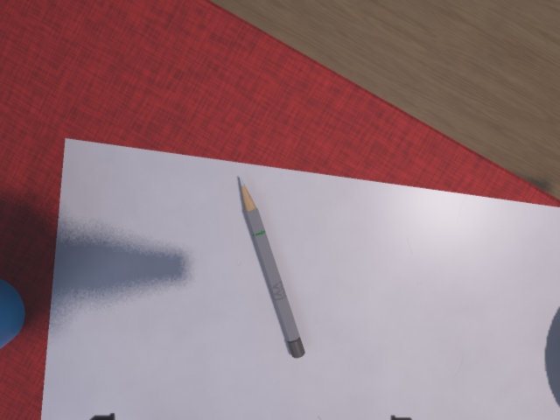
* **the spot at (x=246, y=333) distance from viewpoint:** 323 millimetres.
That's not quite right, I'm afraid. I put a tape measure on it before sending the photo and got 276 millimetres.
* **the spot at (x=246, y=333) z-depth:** 276 millimetres.
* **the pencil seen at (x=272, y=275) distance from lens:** 264 millimetres.
